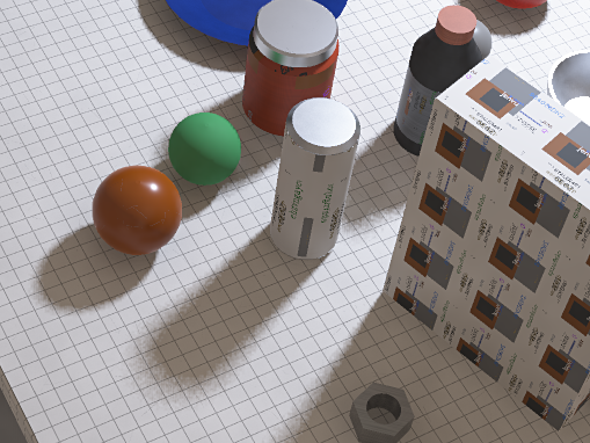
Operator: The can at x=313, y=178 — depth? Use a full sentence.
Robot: The z-distance from the camera to the can at x=313, y=178 is 1011 mm.
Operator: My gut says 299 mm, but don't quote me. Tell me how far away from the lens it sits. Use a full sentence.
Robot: Along the camera's viewing axis, the can at x=313, y=178 is 1011 mm out.
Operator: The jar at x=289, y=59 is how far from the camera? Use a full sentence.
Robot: The jar at x=289, y=59 has a depth from the camera of 1094 mm.
